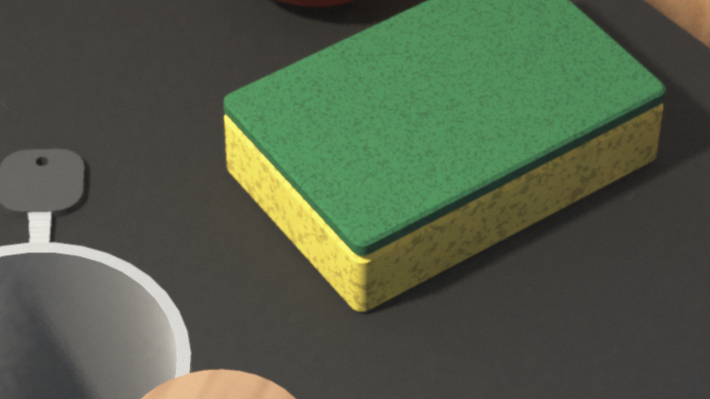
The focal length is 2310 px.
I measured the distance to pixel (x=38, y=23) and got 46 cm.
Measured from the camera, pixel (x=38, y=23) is 46 cm away.
